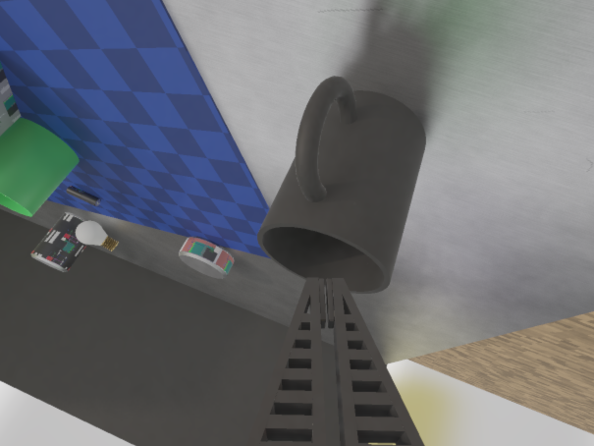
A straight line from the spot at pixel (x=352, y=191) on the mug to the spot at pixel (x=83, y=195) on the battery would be 52.8 cm long.
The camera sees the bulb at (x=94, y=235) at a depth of 68 cm.
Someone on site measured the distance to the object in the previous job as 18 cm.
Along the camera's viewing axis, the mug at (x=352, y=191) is 16.1 cm out.
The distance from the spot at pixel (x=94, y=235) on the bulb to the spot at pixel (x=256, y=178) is 52.4 cm.
